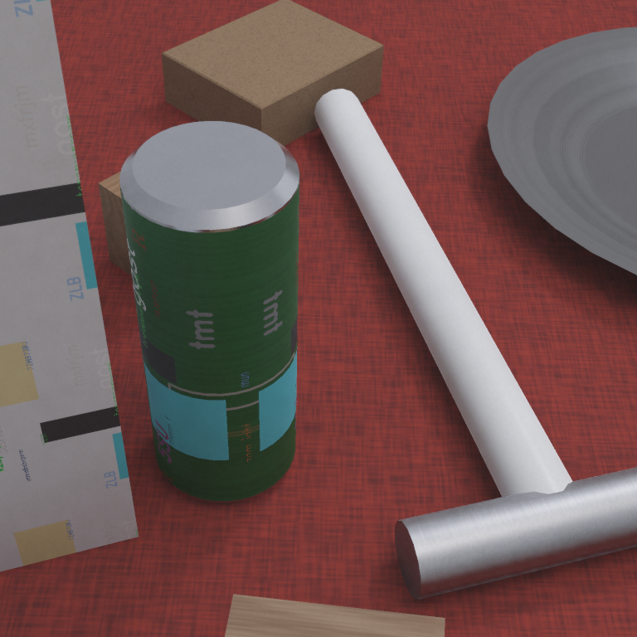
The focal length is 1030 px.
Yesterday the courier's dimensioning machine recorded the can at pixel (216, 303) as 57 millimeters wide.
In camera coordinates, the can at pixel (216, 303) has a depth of 344 millimeters.
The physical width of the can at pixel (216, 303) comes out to 57 millimeters.
